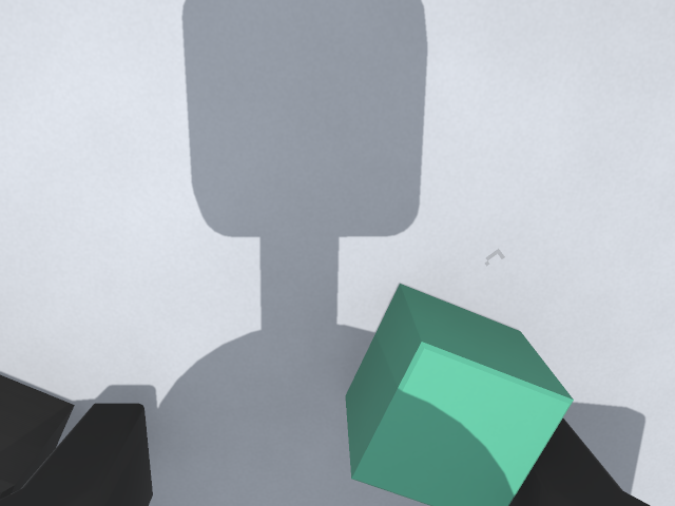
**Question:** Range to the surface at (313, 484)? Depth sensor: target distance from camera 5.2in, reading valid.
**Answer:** The z-distance from the camera to the surface at (313, 484) is 5.2in.

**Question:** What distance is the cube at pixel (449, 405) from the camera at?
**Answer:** The camera depth at the cube at pixel (449, 405) is 3.7in.

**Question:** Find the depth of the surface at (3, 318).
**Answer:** The camera depth at the surface at (3, 318) is 4.6in.

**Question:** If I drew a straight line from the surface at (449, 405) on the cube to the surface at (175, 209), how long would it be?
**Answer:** Going straight from the surface at (449, 405) on the cube to the surface at (175, 209) covers 2.5in.

